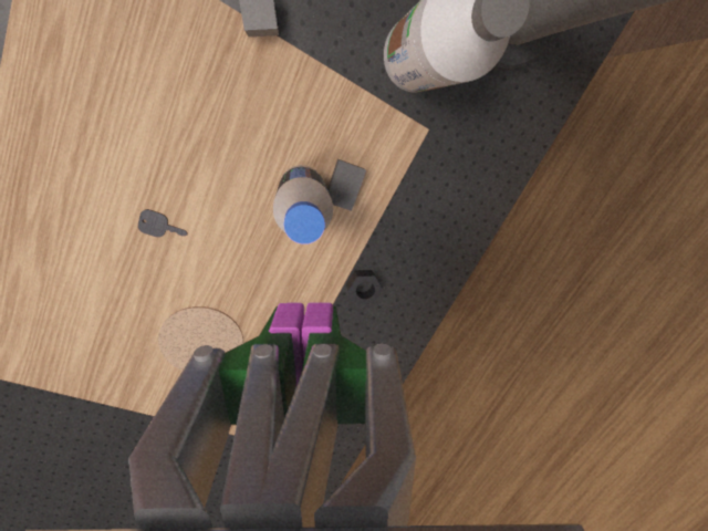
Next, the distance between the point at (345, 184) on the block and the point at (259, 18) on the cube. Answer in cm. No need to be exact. 17
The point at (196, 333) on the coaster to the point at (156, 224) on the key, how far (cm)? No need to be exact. 14
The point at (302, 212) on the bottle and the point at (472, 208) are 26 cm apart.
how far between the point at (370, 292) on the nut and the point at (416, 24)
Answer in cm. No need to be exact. 29
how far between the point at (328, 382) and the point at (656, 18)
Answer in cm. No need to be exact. 139
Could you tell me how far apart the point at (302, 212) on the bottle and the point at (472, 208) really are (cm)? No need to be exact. 26
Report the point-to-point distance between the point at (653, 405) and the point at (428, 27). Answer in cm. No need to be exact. 41
